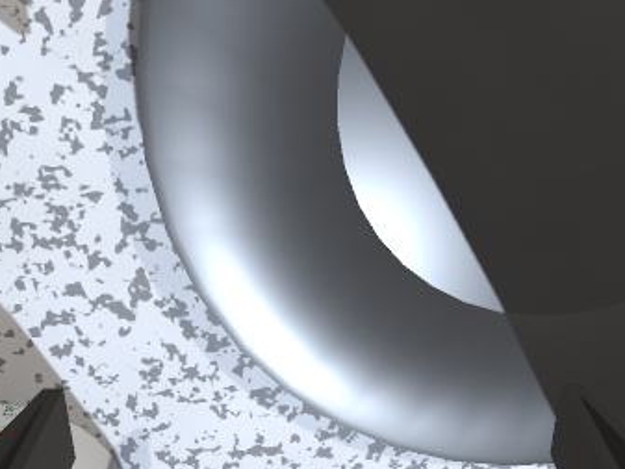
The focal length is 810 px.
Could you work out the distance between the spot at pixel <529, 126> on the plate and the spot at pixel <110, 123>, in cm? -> 11.2 centimeters
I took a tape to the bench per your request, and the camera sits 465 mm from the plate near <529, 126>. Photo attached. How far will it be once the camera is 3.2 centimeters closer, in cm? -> 43.3 centimeters
